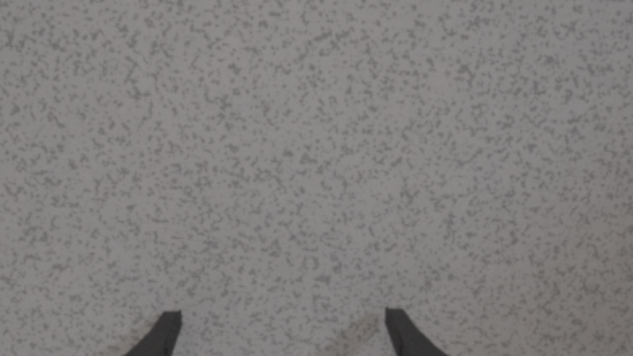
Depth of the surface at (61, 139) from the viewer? About 0.162m.
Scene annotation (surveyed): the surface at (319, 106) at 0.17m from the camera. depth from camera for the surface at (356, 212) It's 0.179m away.
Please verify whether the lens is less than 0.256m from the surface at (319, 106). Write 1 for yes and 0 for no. 1
